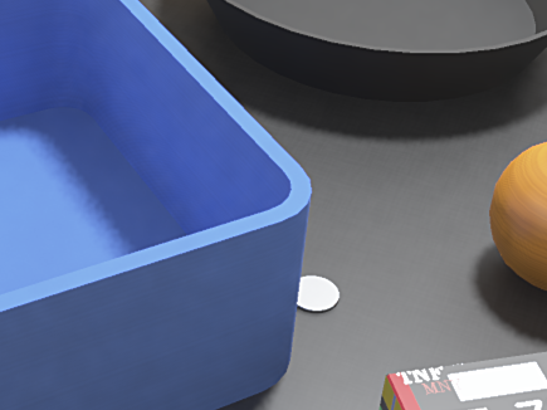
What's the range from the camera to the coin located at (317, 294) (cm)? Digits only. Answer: 52
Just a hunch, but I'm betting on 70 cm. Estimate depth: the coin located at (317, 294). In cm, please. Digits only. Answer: 52
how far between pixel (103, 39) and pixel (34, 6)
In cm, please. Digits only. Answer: 3.8
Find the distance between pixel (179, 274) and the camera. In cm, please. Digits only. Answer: 41.2
